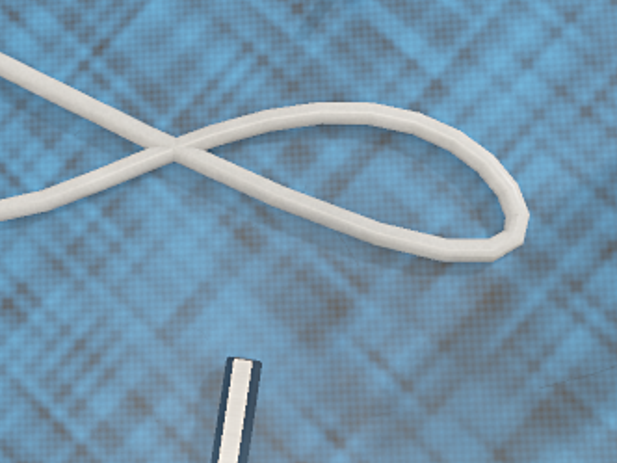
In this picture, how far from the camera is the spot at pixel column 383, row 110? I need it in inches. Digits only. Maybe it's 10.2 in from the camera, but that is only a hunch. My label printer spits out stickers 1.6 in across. 9.2
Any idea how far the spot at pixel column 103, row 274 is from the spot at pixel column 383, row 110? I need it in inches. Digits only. 3.2
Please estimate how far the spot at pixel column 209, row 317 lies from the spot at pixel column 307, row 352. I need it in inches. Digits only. 1
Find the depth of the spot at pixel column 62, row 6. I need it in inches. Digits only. 9.6
